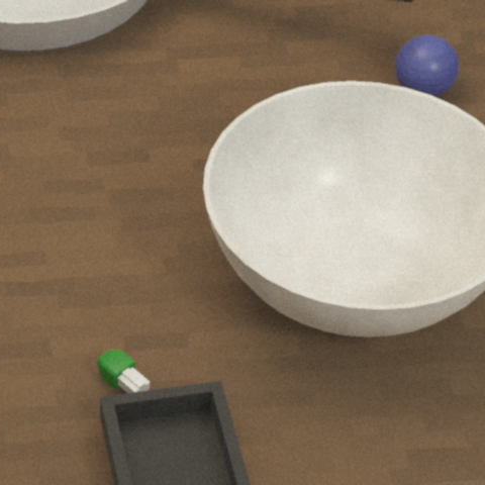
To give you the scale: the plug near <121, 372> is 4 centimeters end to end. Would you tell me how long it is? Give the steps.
Actual size ≈ 4.0 cm, as given
There's nothing to calculate: the length is 4.0 cm.
